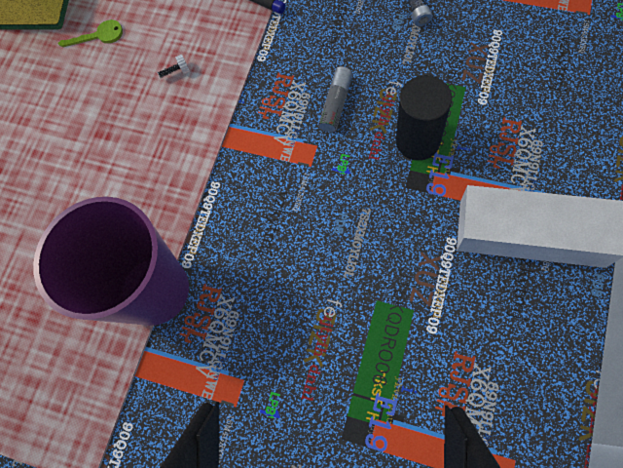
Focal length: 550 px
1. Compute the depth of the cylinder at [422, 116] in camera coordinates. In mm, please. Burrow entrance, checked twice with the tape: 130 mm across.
351
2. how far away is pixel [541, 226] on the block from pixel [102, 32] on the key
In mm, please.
380
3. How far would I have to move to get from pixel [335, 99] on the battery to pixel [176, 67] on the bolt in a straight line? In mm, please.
132
